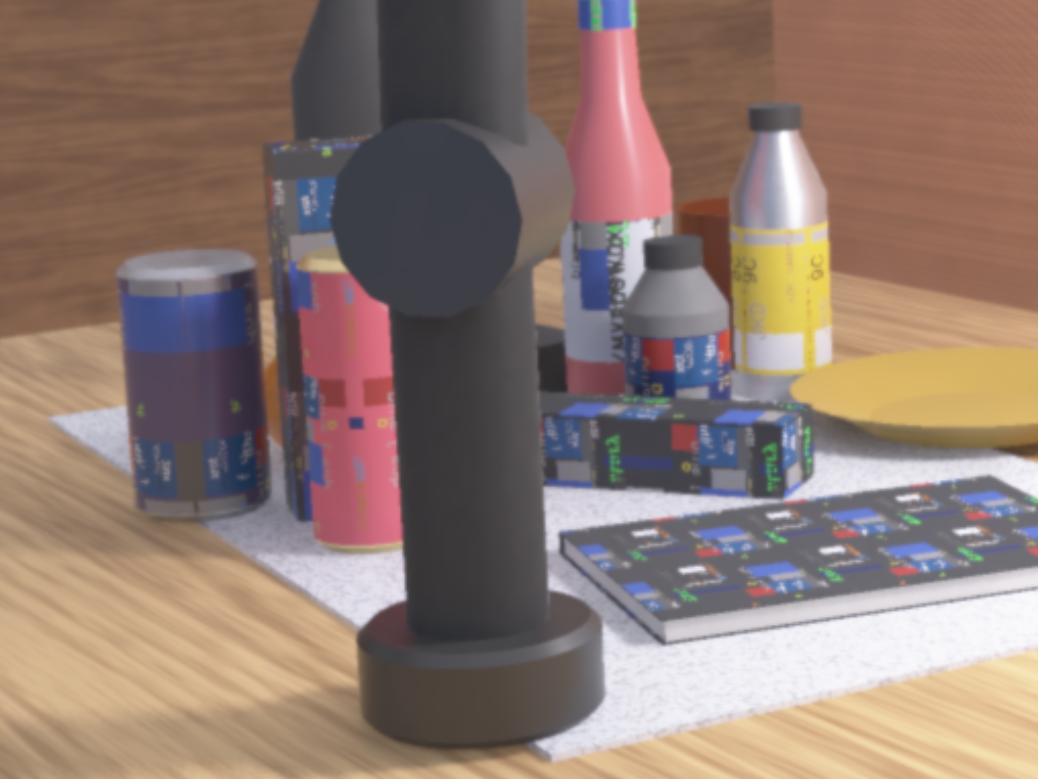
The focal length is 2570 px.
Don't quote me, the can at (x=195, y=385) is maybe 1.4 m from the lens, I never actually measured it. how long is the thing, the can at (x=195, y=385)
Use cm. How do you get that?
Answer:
Distance from the camera ≈ 121.5 cm
Edge pixels: (184, 249), (206, 521)
Apparent span = √((206 - 184)² + (521 - 249)²) = 273 px
True span = distance from the camera × apparent span / focal length = 121.5 × 273 / 2570 = 12.9 cm
